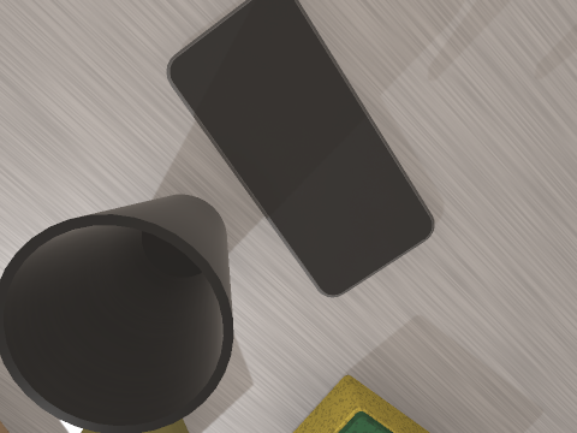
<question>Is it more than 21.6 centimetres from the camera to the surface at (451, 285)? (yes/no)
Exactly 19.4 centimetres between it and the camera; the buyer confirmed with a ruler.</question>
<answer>No.</answer>
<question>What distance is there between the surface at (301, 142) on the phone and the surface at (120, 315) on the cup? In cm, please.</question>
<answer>Approximately 9.7 centimetres.</answer>
